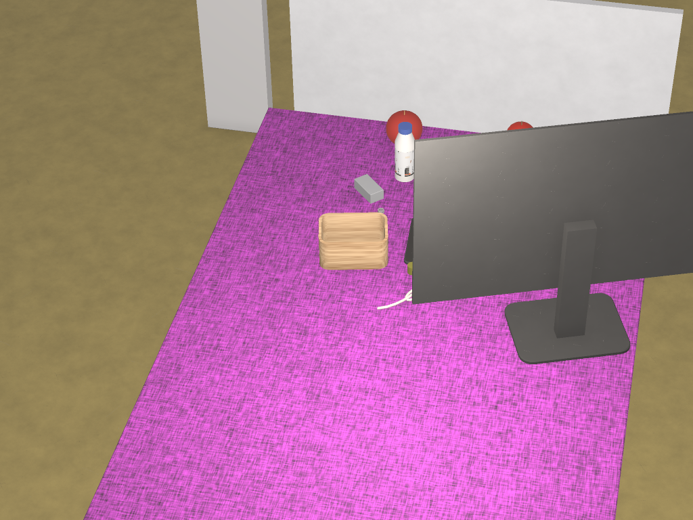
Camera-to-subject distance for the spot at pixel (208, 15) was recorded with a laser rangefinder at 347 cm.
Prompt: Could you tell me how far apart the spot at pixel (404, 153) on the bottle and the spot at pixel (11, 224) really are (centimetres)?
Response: 115 cm

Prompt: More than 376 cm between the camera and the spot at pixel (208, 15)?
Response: no

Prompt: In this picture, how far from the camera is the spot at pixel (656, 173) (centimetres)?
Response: Depth: 221 cm.

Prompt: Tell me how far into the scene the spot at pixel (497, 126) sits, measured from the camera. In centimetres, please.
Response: Depth: 301 cm.

